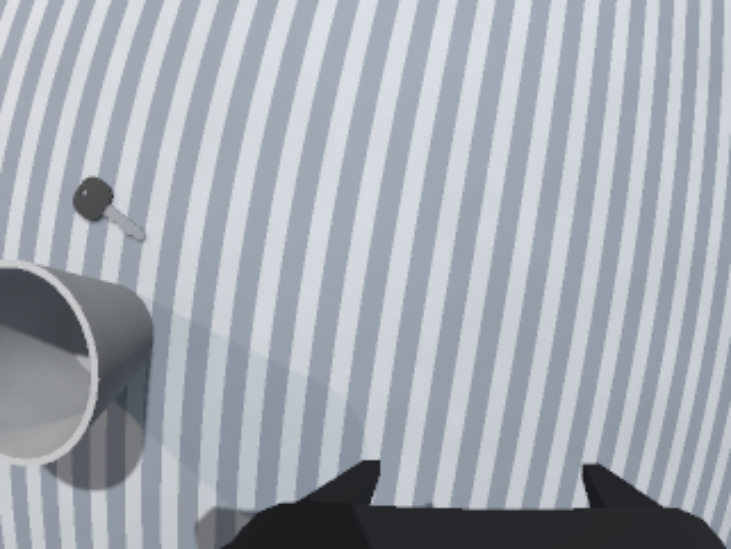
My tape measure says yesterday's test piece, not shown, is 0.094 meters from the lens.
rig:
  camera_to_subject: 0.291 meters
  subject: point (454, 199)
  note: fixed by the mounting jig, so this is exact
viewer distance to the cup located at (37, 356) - 0.239 meters
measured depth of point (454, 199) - 0.291 meters
